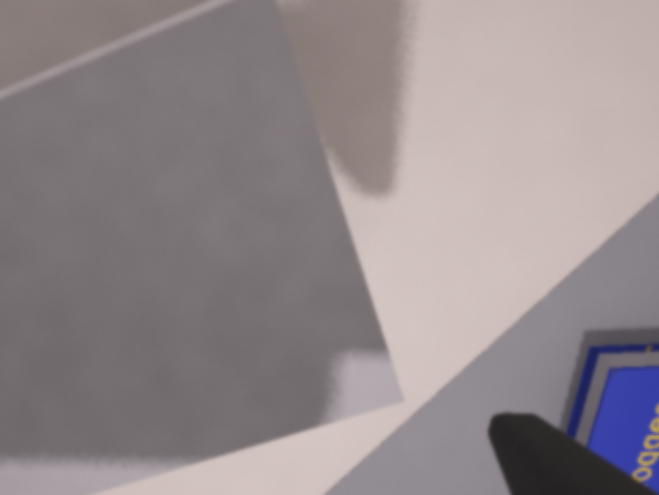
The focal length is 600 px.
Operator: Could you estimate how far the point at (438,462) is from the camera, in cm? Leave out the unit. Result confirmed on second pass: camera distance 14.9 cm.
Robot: 14.9
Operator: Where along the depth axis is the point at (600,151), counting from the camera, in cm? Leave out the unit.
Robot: 12.2
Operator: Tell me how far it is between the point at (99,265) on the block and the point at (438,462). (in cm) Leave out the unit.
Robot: 11.1
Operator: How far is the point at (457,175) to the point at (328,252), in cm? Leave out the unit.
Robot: 5.7
